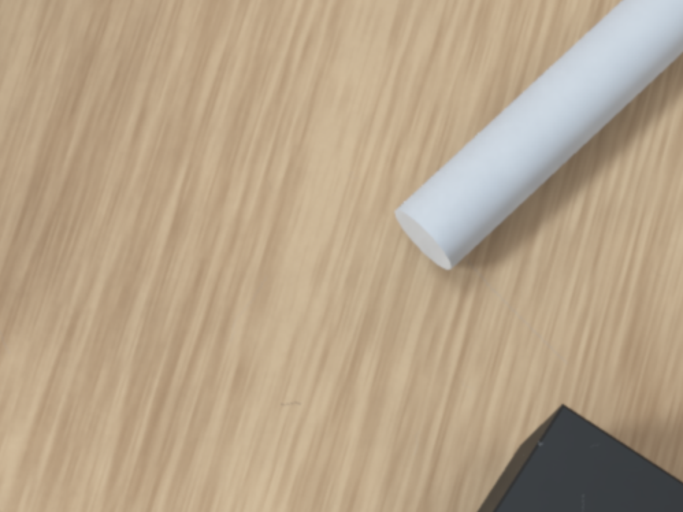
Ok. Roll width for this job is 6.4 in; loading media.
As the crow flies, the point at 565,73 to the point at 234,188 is 4 in.
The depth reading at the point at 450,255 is 23 in.
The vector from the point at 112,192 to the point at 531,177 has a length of 5 in.
